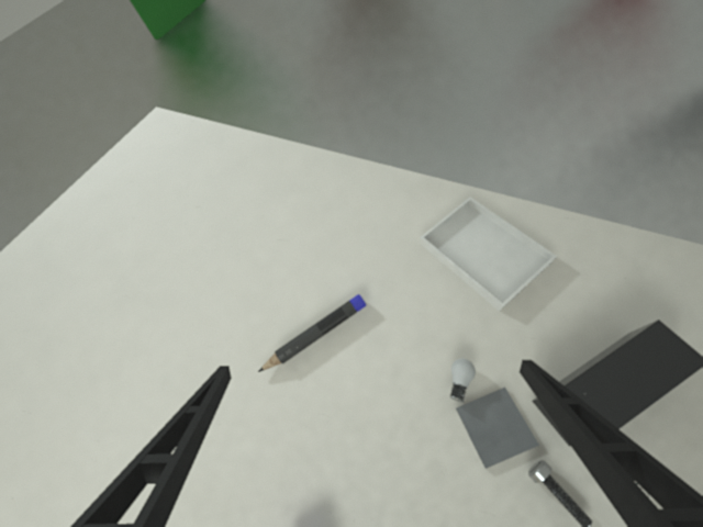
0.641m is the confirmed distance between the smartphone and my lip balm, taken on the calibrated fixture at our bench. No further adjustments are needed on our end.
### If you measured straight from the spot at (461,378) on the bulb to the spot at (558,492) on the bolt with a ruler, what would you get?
0.109m.

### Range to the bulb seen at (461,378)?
0.299m.

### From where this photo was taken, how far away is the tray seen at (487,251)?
0.375m.

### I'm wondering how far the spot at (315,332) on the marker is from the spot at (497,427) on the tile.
0.199m.

